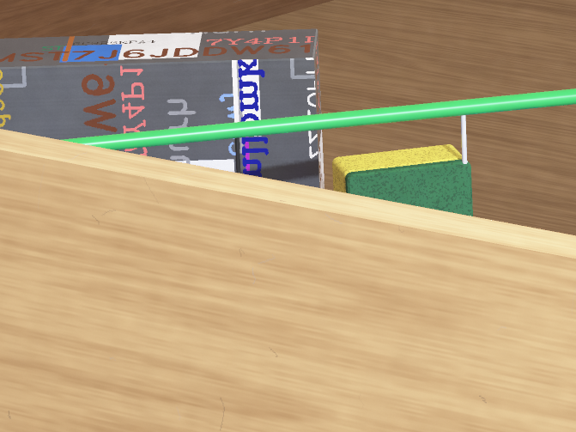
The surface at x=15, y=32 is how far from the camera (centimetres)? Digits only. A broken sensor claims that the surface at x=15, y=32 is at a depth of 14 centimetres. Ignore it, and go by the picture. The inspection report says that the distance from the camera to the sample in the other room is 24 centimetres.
626
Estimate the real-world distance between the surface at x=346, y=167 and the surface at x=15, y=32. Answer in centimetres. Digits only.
394
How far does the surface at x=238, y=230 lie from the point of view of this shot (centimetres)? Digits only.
166
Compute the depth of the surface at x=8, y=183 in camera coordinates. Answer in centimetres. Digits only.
172
